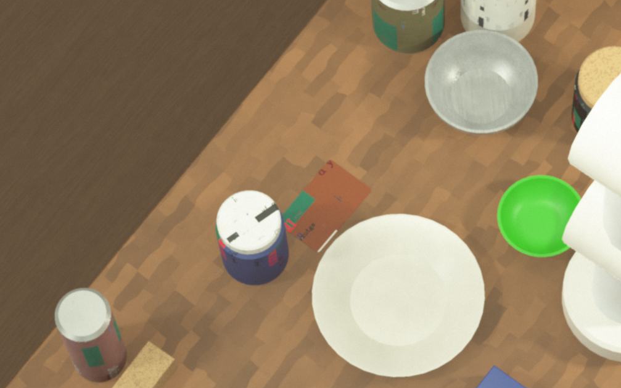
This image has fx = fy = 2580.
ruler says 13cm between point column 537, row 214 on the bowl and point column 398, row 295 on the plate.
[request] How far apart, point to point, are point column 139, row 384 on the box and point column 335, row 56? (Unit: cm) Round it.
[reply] around 33cm
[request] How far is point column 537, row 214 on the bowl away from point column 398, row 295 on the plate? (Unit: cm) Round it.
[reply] 13cm
